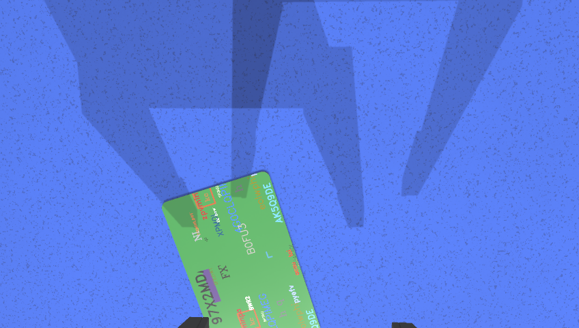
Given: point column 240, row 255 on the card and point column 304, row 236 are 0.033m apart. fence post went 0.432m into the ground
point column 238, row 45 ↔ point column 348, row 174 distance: 0.078m.
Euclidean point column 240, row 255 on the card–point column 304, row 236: 0.033m.
